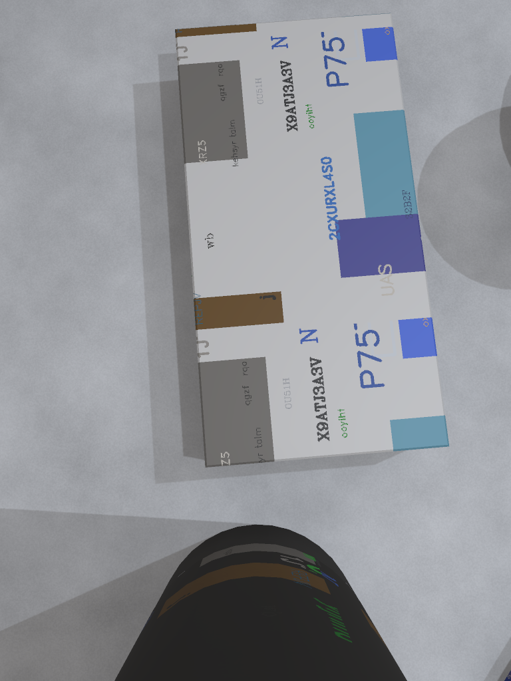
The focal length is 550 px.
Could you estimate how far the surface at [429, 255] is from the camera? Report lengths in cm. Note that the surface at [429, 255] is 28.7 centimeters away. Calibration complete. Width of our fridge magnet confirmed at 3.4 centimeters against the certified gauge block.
28.7

